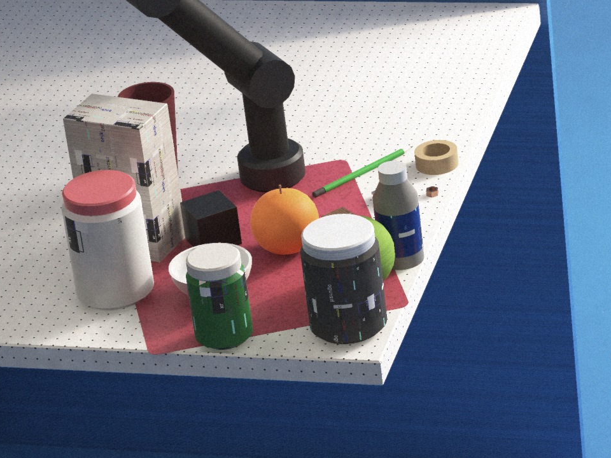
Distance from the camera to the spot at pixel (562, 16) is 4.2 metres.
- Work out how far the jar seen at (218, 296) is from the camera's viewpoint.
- about 2.36 metres
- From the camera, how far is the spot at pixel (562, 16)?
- 4.2 metres
